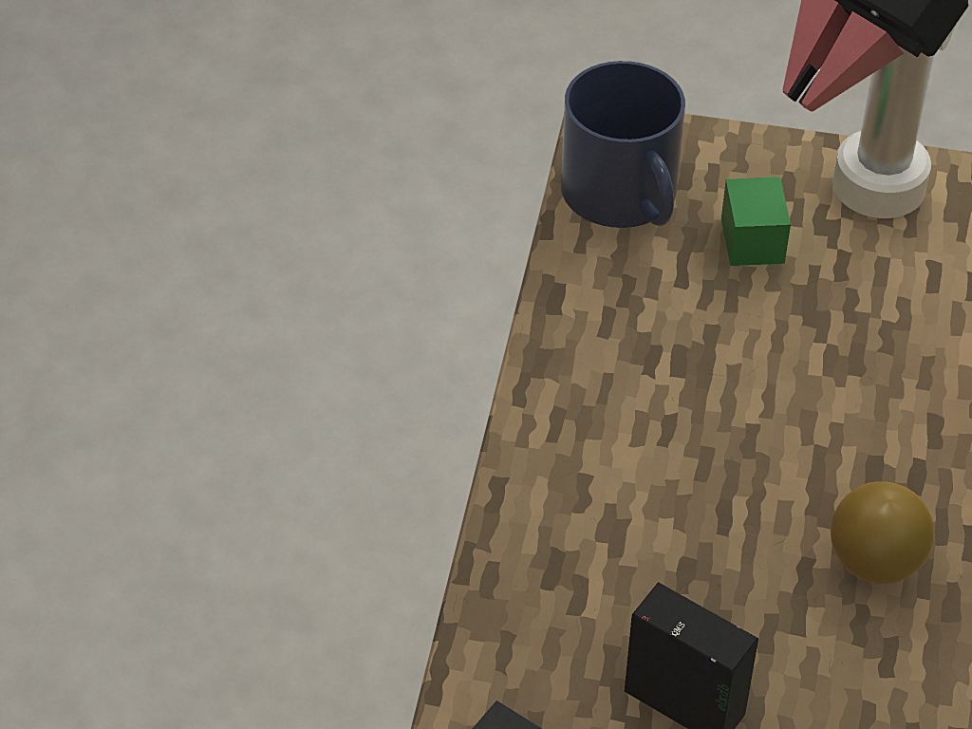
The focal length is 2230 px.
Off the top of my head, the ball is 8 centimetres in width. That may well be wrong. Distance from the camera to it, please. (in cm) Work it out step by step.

Real span ≈ 6.5 cm
Edges: (831, 532), (933, 532)
Span in pixels = 933 − 831 = 102 px
Distance from the camera = focal length × real span ÷ span in pixels = 2230 × 6.5 ÷ 102 = 142.1 cm
